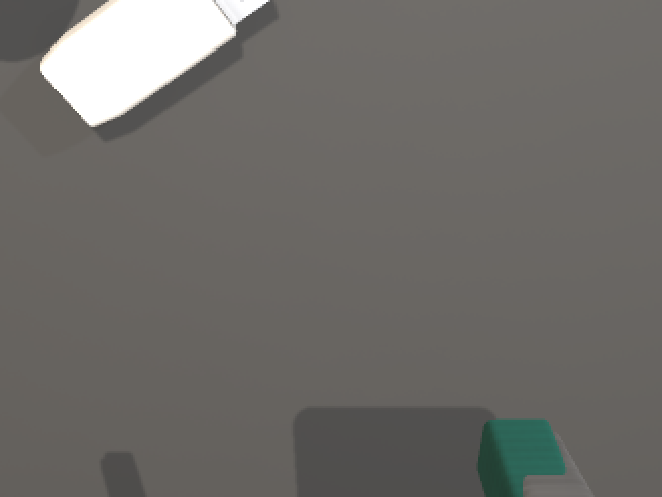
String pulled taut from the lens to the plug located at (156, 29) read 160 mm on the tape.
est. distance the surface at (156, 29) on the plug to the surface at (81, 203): 45 mm
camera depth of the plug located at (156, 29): 160 mm
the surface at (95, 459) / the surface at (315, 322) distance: 67 mm
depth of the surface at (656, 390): 235 mm
